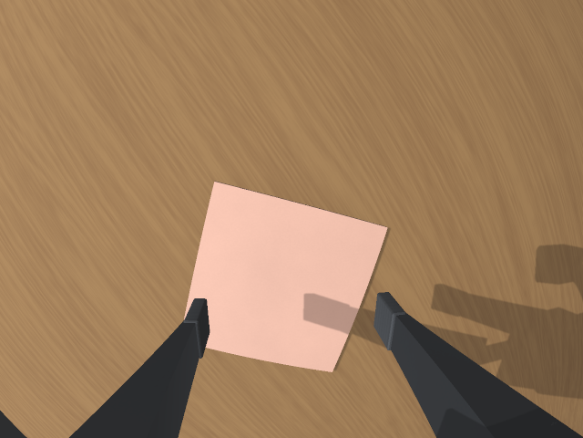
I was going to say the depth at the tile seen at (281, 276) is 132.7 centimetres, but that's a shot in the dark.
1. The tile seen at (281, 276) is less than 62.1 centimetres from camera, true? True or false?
True
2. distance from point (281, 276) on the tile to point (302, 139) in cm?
7.1 centimetres
